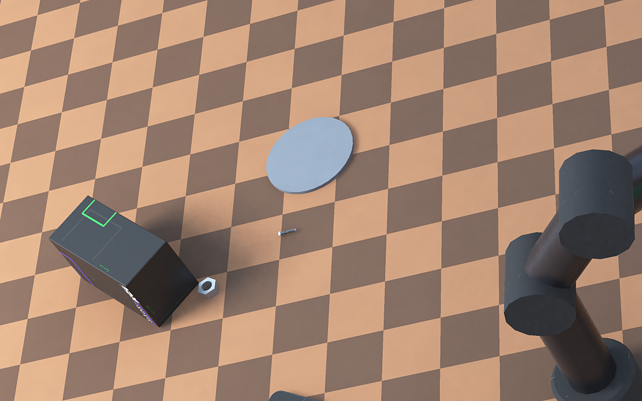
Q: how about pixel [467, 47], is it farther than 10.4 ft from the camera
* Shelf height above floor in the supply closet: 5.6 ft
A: No
